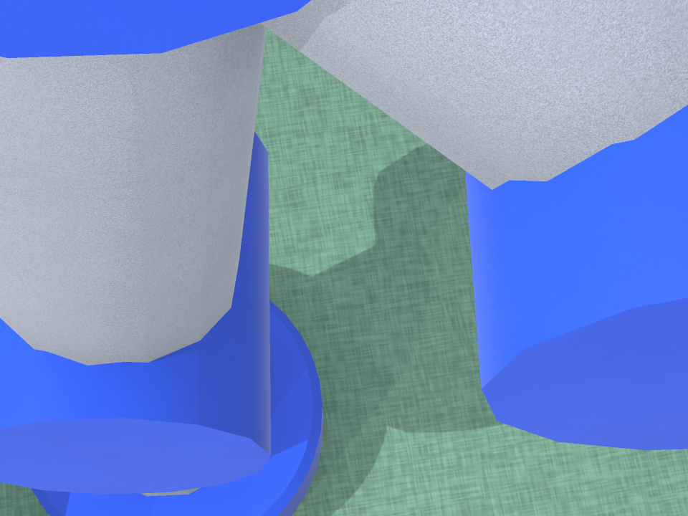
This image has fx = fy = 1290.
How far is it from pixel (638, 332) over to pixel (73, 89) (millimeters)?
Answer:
107 mm.
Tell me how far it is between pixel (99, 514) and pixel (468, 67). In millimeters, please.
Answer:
391 mm.
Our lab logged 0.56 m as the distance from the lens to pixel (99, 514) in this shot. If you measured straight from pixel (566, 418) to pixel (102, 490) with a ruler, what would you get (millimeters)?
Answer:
258 mm.
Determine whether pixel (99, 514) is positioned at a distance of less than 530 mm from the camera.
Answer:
Nope.
